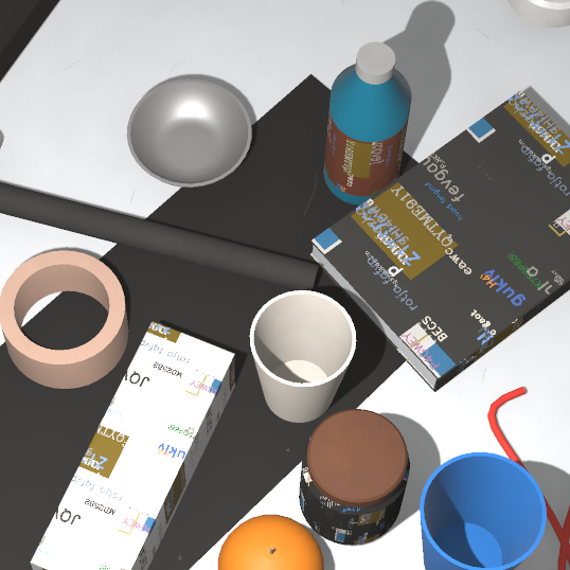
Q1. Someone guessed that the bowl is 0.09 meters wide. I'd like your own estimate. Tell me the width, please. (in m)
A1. 0.11

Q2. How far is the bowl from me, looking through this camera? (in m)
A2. 1.53

